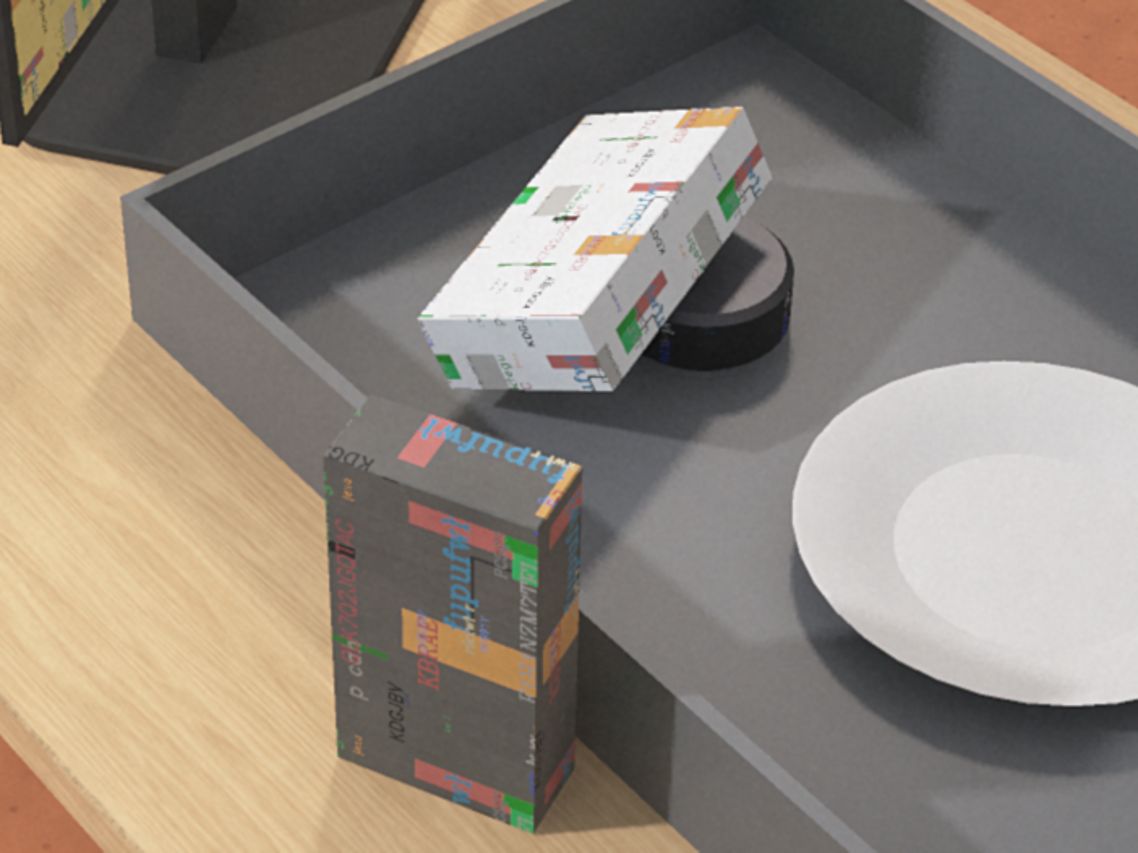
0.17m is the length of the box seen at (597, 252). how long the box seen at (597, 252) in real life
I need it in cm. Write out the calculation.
Actual size ≈ 17.0 cm (given)
Answer: 17.0 cm
